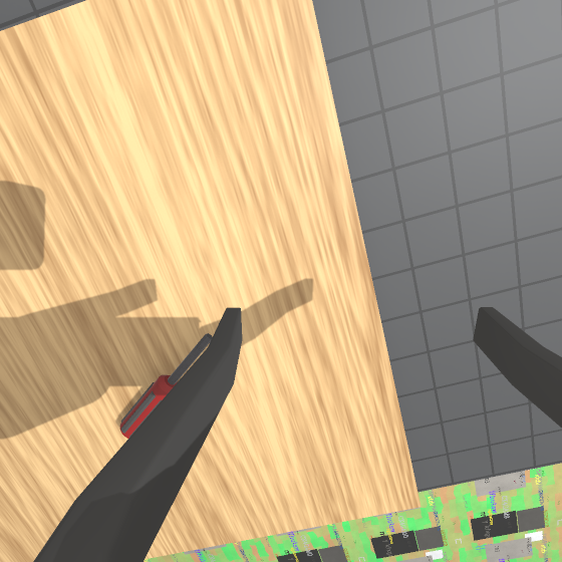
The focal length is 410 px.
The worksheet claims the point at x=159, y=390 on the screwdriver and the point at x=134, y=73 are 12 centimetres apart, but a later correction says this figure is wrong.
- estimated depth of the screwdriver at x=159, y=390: 26 centimetres
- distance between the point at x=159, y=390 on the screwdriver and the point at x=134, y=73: 18.3 centimetres
